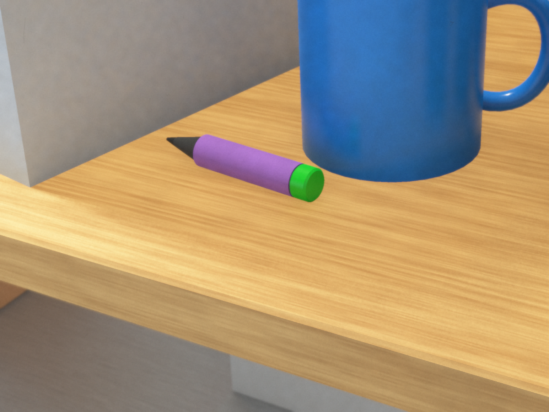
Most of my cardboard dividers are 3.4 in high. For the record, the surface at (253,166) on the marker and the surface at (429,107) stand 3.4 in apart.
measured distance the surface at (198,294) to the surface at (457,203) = 5.2 in
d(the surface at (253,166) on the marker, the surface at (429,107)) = 3.4 in
